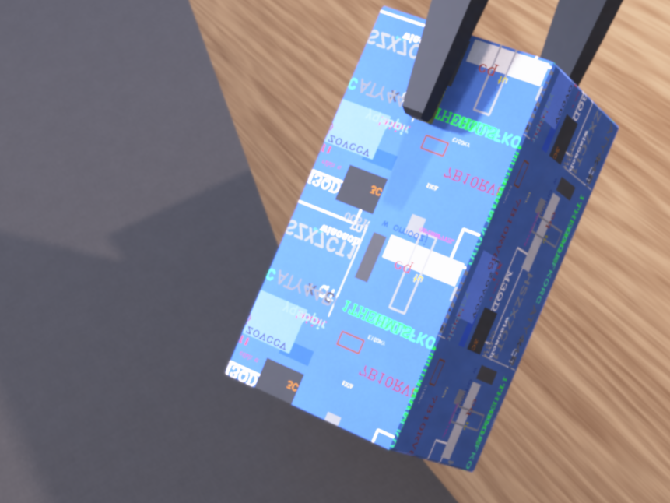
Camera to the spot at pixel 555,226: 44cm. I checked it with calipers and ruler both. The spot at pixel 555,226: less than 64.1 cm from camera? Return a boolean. True
